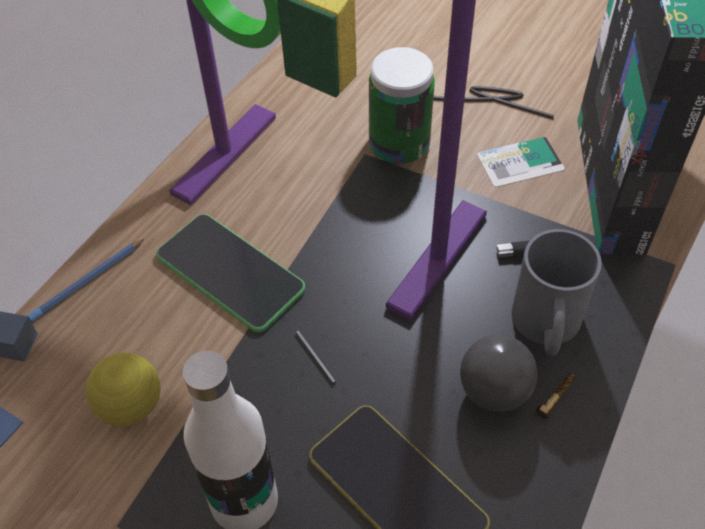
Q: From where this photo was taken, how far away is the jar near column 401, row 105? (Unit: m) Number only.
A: 0.943
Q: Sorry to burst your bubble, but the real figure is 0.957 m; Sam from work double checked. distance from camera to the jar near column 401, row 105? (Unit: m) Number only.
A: 0.957
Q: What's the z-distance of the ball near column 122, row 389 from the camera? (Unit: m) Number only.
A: 0.801
